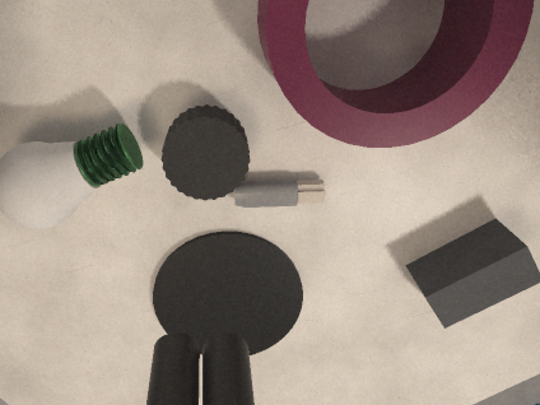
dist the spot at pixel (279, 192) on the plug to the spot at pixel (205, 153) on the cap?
50 mm

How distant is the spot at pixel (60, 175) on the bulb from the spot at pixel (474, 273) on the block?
224 mm

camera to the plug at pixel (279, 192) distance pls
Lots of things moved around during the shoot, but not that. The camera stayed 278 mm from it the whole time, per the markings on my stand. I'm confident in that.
278 mm

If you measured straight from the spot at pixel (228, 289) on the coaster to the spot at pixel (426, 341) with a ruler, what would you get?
141 mm

